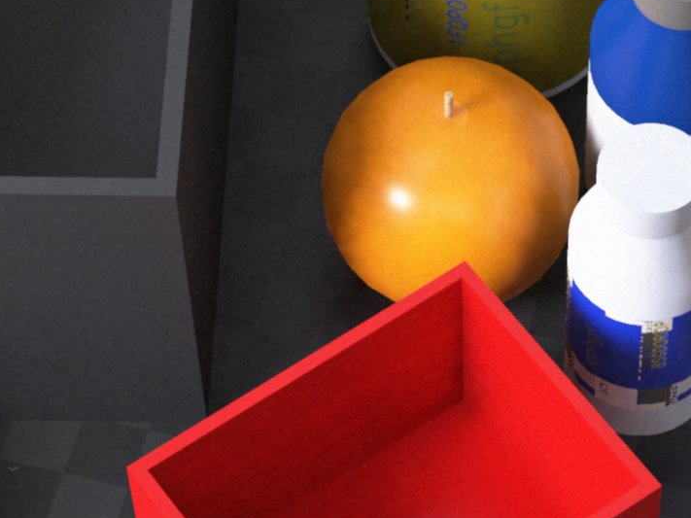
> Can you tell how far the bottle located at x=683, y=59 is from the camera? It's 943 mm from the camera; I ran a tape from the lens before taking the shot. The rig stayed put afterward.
943 mm.
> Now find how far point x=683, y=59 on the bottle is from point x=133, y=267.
166 mm.
